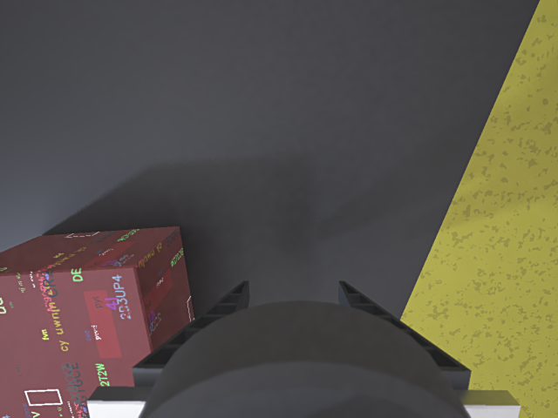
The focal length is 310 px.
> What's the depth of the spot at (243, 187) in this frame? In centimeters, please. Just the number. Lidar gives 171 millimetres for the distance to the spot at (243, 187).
17.1
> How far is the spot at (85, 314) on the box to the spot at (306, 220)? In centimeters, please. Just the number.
11.3
